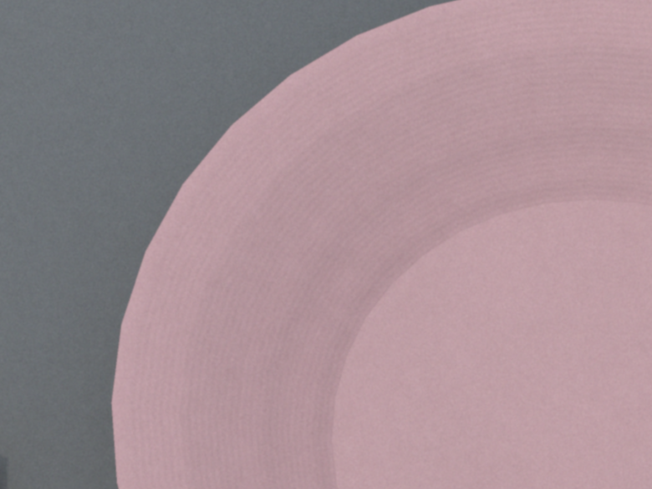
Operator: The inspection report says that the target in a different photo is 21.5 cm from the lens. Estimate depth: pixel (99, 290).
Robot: Close to 46.8 cm.
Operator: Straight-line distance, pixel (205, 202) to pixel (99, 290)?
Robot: approx 2.7 cm
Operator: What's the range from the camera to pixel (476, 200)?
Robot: Maybe 47 cm.
